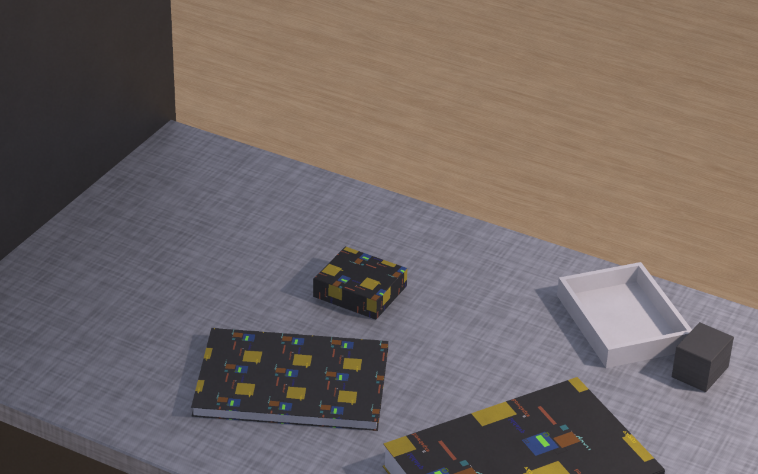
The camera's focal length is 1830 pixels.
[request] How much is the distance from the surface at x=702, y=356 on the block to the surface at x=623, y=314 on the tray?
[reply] Somewhere around 0.15 m.
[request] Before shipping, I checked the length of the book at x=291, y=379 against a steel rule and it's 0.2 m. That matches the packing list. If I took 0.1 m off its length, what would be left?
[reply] Going by the figure you gave, it's 0.1 m.
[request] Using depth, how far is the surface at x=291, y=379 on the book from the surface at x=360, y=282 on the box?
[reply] 0.17 m
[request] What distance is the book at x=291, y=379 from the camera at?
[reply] 1.98 m from the camera.
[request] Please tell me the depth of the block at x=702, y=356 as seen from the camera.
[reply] 1.99 m from the camera.
